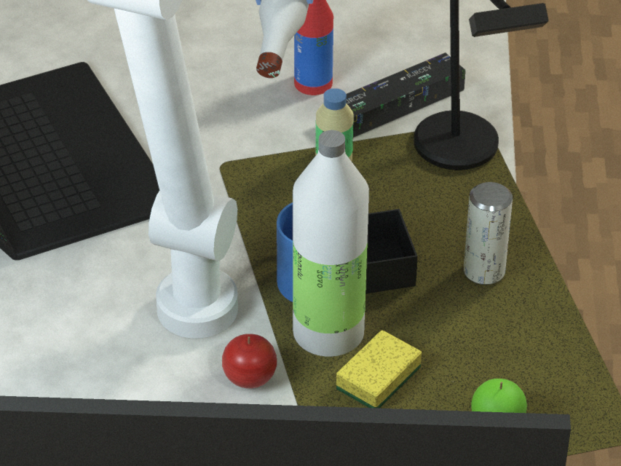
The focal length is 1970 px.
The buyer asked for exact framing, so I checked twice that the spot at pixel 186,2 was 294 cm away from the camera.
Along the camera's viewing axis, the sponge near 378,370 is 235 cm out.
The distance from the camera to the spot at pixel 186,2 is 294 cm.
